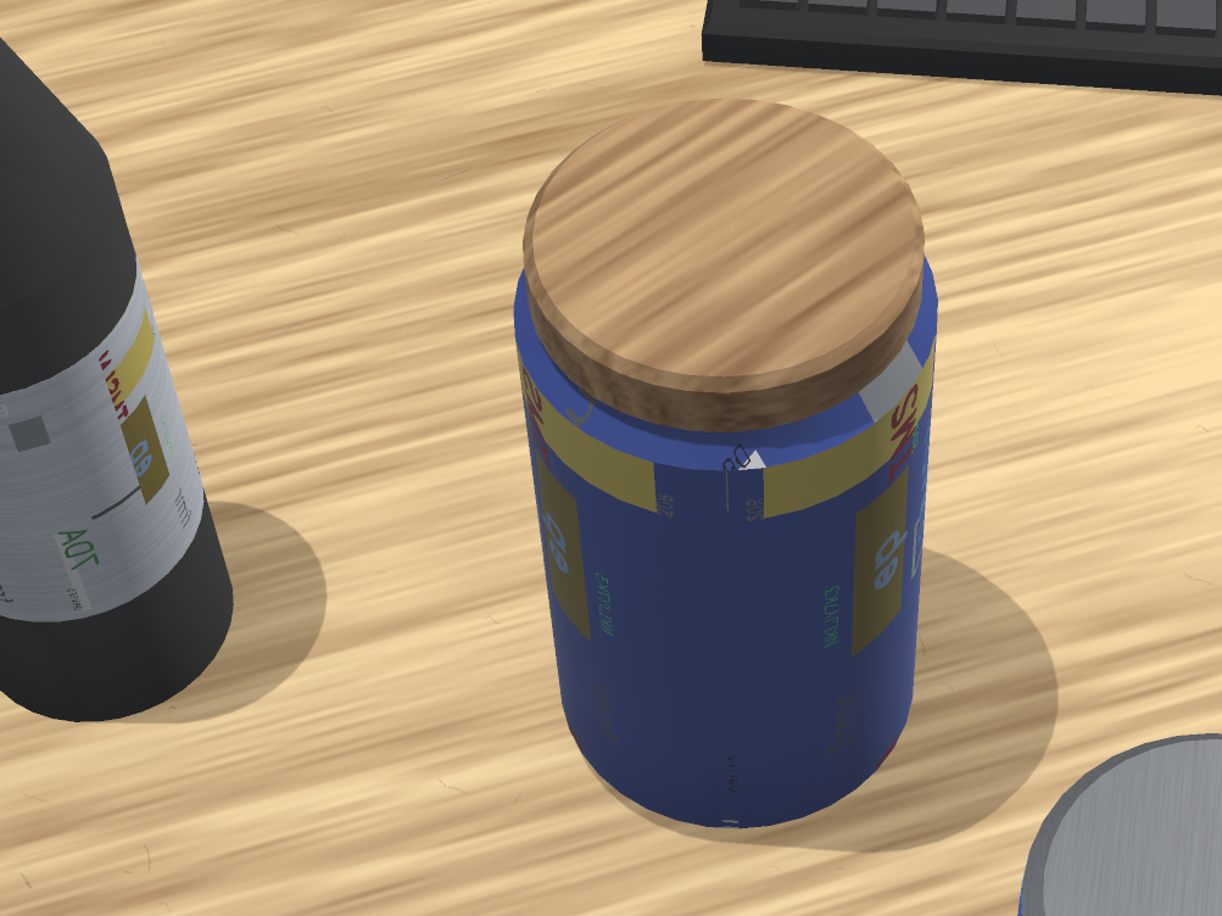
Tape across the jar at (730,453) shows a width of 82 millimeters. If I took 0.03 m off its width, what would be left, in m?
0.052 m.
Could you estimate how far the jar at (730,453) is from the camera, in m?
0.497 m.
